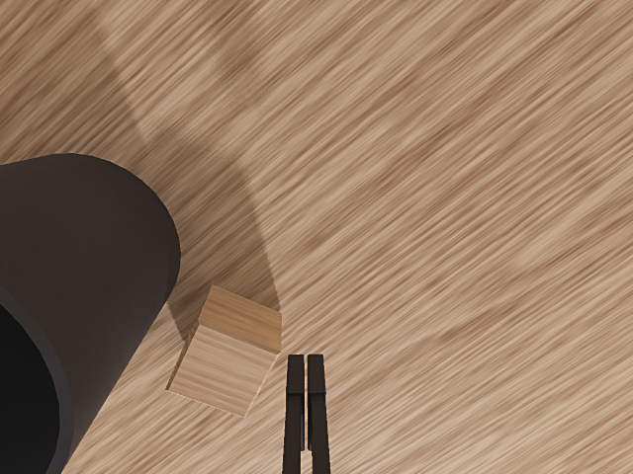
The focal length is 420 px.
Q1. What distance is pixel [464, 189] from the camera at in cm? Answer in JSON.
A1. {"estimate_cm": 18.6}

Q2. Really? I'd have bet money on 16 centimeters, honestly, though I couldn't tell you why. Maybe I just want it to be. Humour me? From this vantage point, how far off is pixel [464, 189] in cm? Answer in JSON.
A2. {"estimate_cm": 18.6}

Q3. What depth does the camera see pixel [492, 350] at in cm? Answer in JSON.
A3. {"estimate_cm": 21.2}

